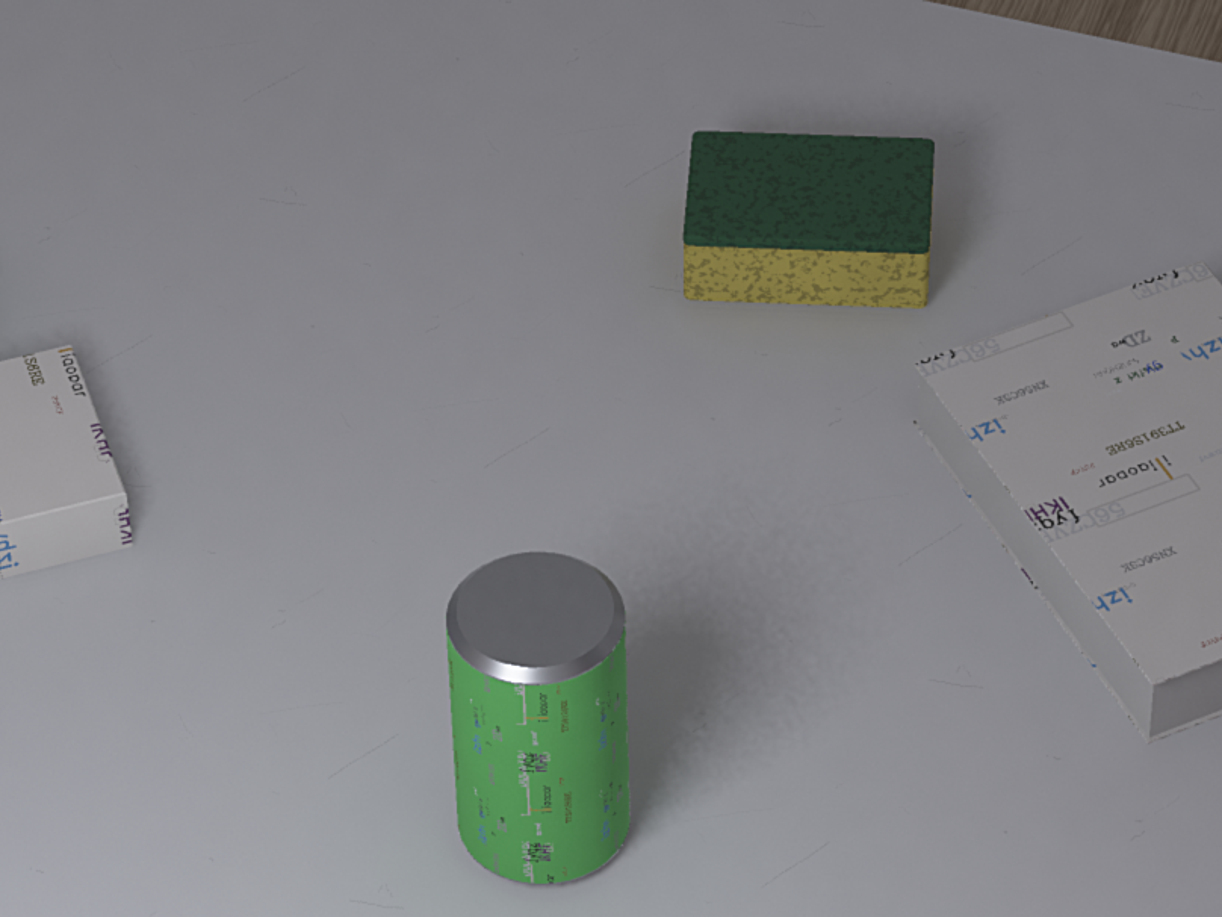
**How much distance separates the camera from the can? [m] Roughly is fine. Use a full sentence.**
The can sits 2m from the camera.

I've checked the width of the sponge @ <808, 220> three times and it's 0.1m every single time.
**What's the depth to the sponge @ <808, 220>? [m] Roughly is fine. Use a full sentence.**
In camera coordinates, the sponge @ <808, 220> has a depth of 2.2m.

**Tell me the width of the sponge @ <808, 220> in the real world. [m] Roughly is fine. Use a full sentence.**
The width of the sponge @ <808, 220> is 0.1m.

